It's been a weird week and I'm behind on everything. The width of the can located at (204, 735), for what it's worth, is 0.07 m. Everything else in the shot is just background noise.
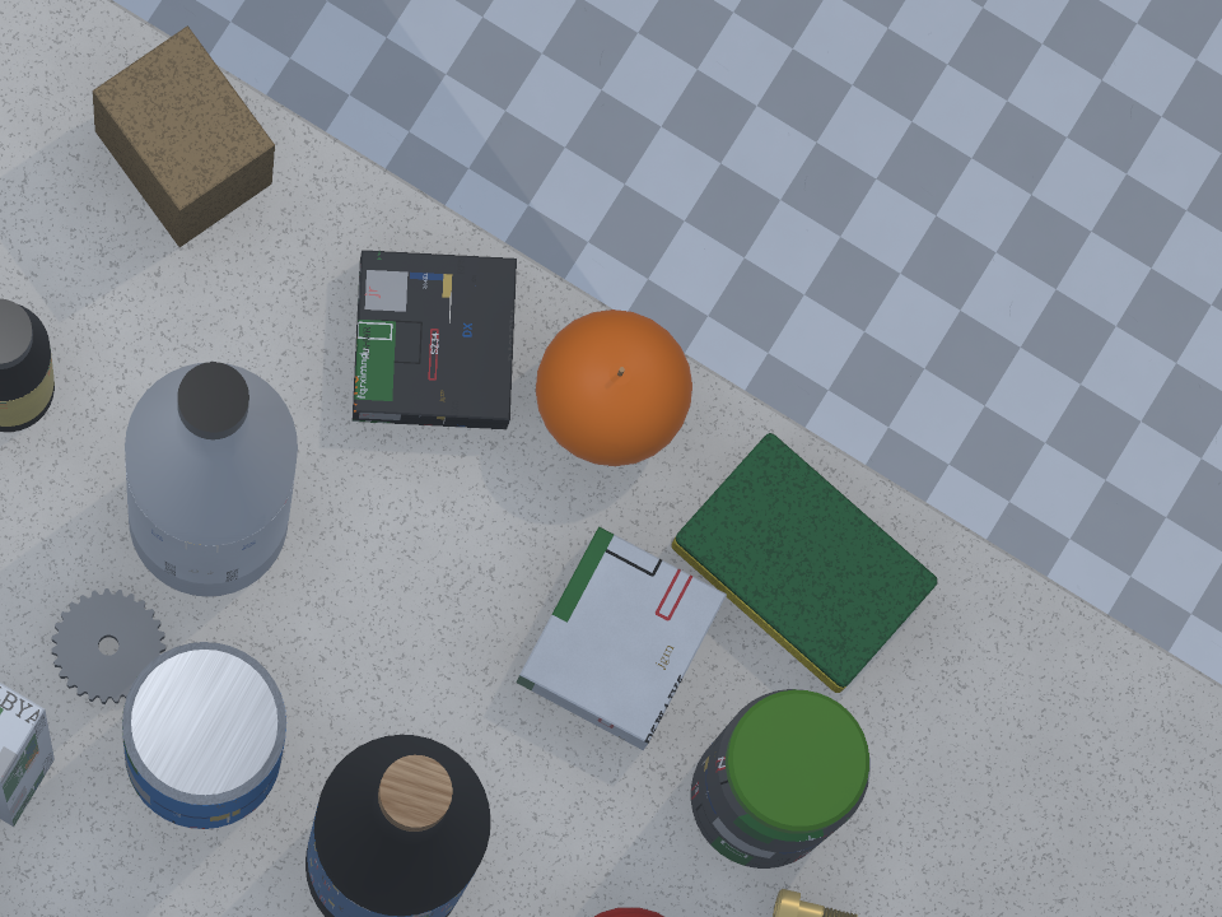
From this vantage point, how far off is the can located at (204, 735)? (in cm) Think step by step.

Real size = 7.0 cm (given)
Edge pixels: (124, 735), (285, 735)
Size in the image = 285 − 124 = 161 px
Focal length ≈ 5070 px
Depth = focal length × real size ÷ size in the image = 5070 × 7.0 ÷ 161 = 220.4 cm
